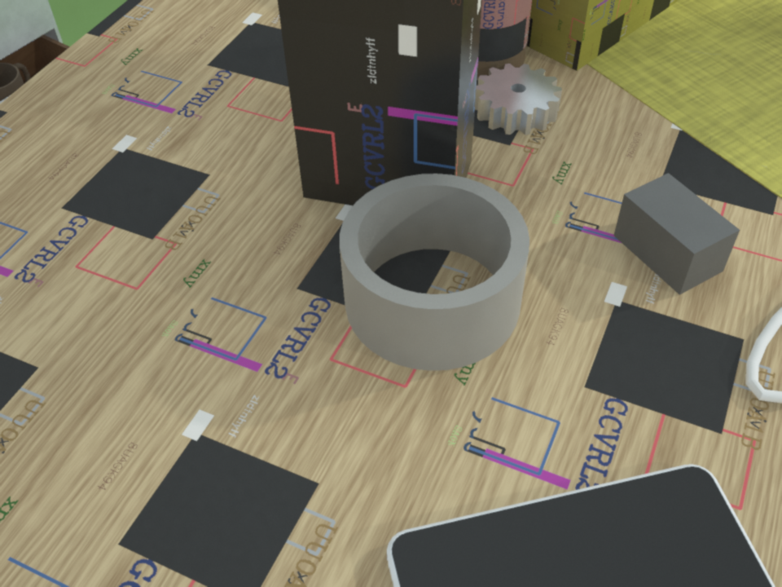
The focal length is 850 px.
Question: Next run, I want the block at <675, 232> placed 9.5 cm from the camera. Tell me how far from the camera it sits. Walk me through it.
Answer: Actual size ≈ 4.5 cm
Edge pixels: (647, 265), (700, 198)
Size in pixels = √((700 - 647)² + (265 - 198)²) = 85 px
Distance from the camera = focal length × actual size / size in pixels = 850 × 4.5 / 85 = 45.0 cm
